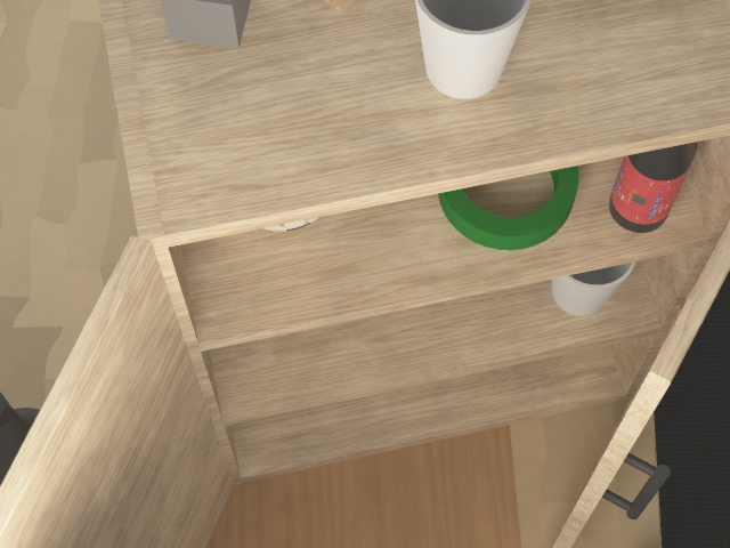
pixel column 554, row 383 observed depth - 53.1 inches.
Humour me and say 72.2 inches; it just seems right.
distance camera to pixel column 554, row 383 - 53.1 inches.
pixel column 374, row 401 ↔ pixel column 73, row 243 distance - 14.8 inches.
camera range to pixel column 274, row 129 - 33.4 inches.
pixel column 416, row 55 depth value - 34.4 inches.
